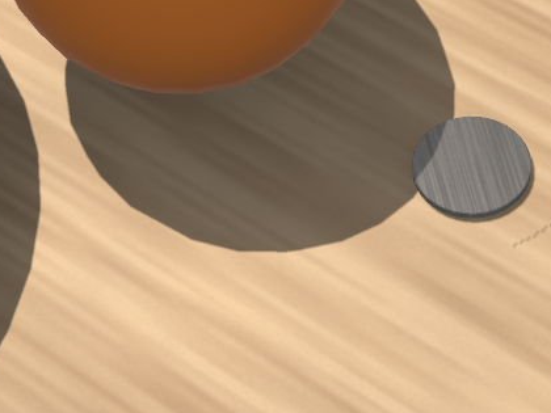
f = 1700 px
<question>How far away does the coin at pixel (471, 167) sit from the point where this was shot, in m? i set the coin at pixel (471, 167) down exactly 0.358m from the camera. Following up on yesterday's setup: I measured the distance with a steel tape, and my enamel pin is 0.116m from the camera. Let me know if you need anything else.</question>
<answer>0.358m</answer>
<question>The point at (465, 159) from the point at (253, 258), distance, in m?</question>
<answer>0.05m</answer>
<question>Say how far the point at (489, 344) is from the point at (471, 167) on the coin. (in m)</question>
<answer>0.042m</answer>
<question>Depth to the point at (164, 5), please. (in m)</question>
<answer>0.329m</answer>
